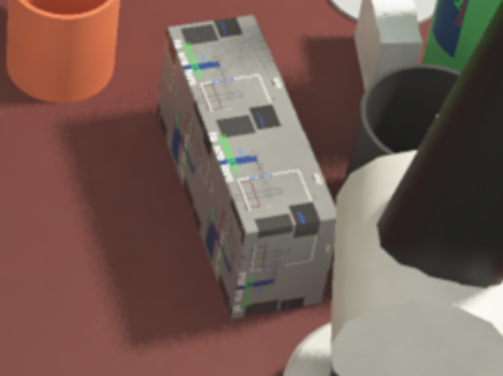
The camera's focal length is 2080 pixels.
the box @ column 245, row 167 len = 0.2 m.
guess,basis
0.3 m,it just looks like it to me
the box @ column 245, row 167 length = 0.2 m.
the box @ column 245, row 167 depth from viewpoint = 1.3 m.
